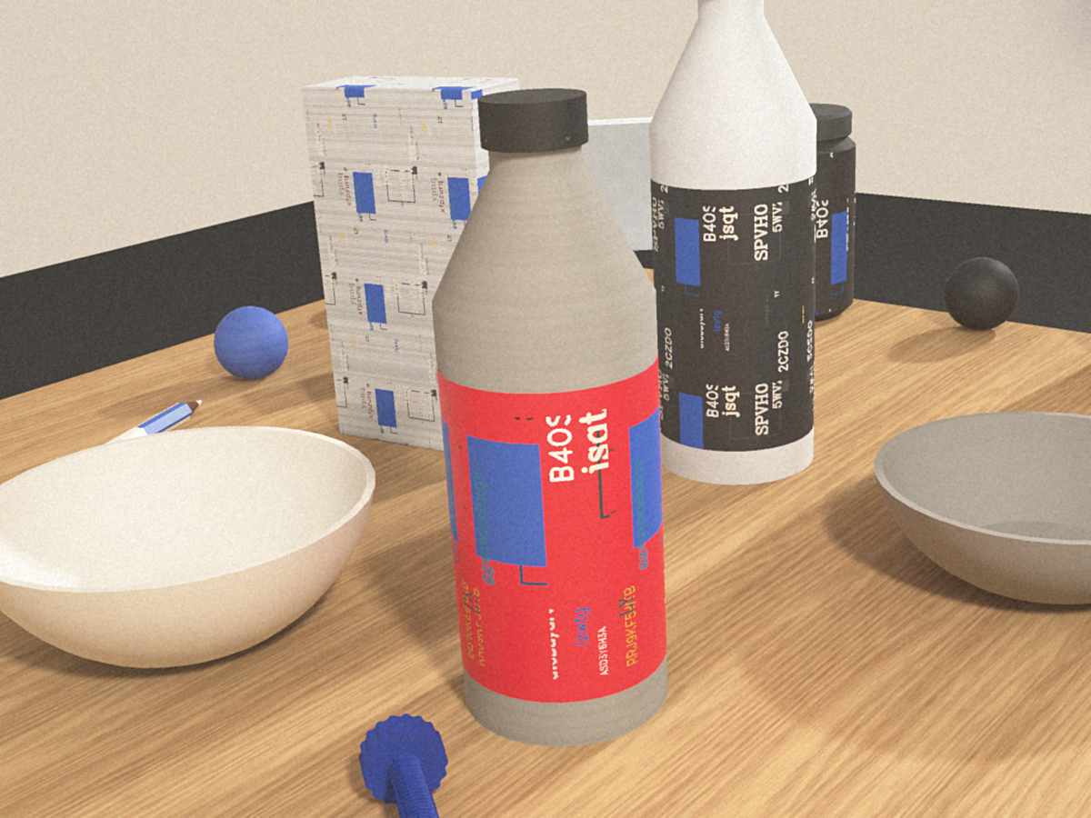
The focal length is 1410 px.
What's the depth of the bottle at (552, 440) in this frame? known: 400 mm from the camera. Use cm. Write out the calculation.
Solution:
Distance: about 40.0 cm (given)
So the depth is 40.0 cm.
